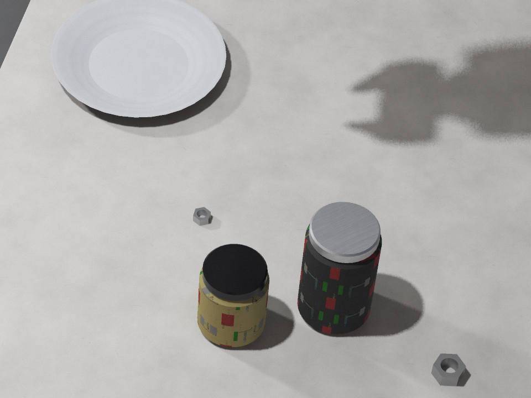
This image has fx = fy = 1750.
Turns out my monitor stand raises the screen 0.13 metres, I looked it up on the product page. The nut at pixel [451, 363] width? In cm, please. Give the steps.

Depth ≈ 196.2 cm
Endpoints: (432, 368), (464, 370)
Apparent span = √((464 - 432)² + (370 - 368)²) = 32 px
True span = depth × apparent span / focal length = 196.2 × 32 / 1750 = 3.6 cm
